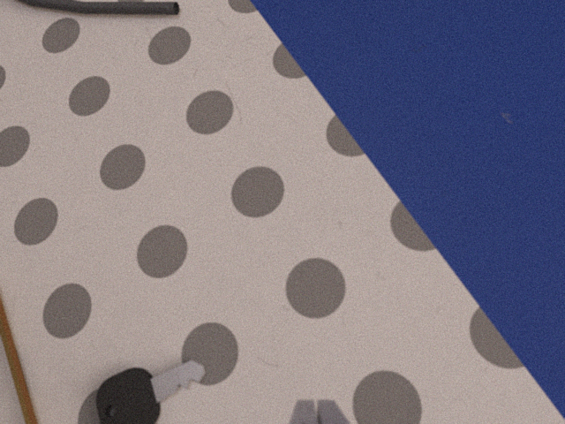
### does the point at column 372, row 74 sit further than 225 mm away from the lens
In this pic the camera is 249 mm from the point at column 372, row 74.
Yes.

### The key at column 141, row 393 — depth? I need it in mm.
~214 mm.

